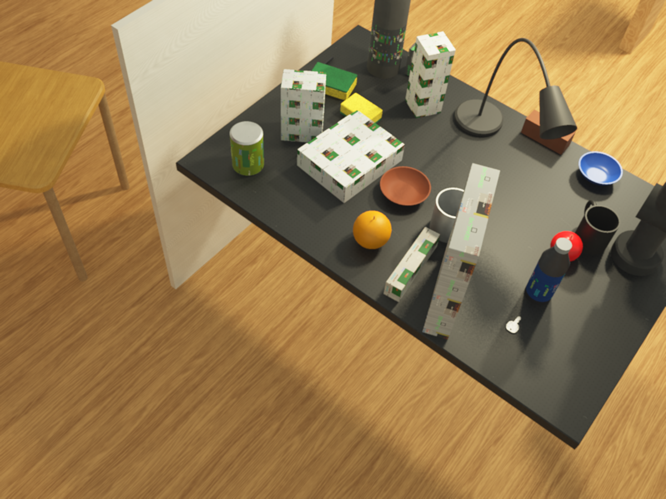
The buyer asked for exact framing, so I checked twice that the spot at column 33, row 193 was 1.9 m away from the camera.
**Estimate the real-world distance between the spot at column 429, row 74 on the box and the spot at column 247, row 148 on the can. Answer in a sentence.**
I get 0.37 m.

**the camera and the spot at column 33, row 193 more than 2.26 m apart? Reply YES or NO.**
NO

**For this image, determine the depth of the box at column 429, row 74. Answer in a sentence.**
That's 1.34 m.

